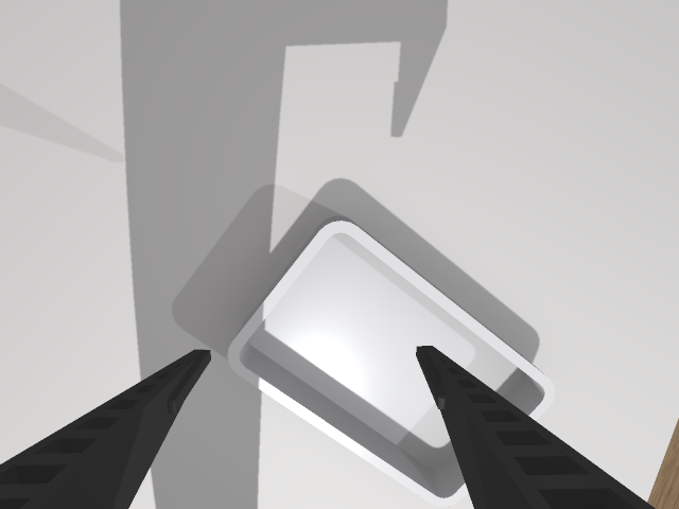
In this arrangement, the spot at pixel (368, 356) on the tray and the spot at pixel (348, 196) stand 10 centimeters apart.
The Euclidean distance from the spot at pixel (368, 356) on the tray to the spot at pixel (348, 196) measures 10 centimeters.
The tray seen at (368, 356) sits 23.4 centimeters from the camera.
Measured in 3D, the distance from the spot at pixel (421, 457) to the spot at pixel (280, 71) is 25.5 centimeters.
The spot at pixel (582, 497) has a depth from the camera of 5.8 centimeters.
